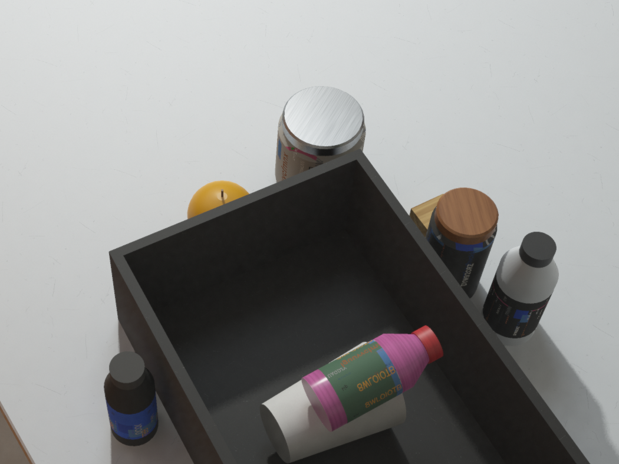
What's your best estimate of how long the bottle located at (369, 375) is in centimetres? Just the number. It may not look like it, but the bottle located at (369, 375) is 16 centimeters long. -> 16
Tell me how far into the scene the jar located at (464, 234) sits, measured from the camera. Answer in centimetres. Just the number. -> 138.8
